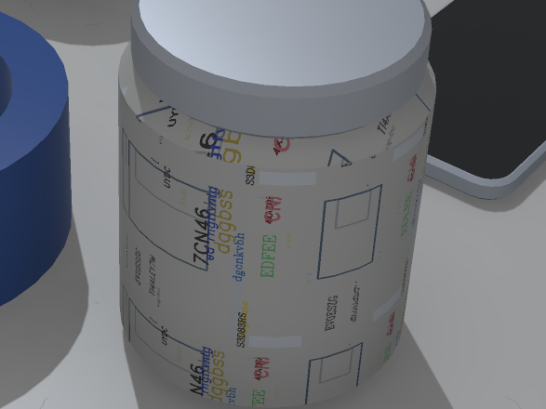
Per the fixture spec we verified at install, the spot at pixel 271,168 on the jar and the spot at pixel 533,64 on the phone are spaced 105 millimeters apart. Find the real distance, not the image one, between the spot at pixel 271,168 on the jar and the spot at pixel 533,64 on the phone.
105 millimeters

